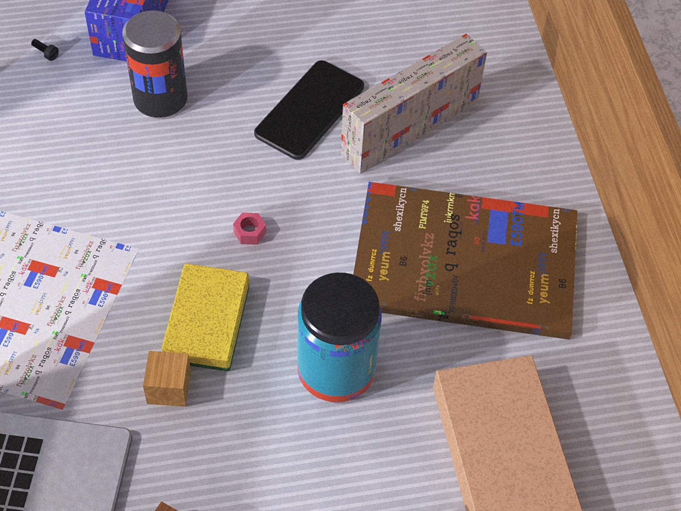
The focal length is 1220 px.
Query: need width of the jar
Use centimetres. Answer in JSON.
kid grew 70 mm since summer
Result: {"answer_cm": 8}
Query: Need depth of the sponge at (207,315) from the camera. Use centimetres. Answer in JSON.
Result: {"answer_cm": 130}
